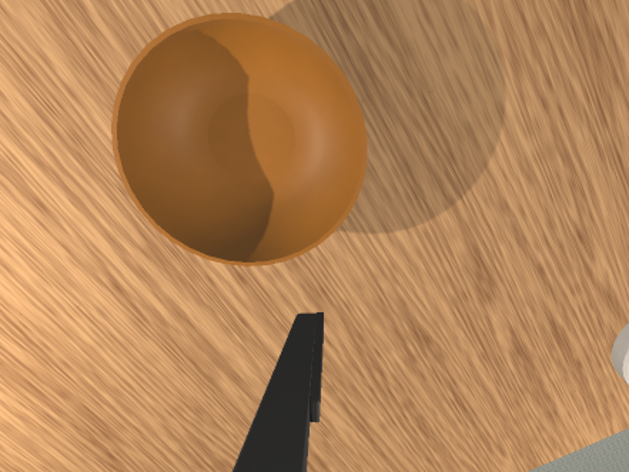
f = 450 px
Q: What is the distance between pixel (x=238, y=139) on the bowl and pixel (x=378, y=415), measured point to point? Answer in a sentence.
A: It comes to 28.6 cm.
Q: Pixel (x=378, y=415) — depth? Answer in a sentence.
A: I'd say 42.5 cm.
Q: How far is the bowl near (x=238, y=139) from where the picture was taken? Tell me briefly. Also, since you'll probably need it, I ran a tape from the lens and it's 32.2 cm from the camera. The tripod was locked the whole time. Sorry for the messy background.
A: Depth: 32.2 cm.
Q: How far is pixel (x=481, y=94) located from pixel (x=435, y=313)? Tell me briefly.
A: 18.1 cm
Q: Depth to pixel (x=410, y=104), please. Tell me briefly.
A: Depth: 31.7 cm.
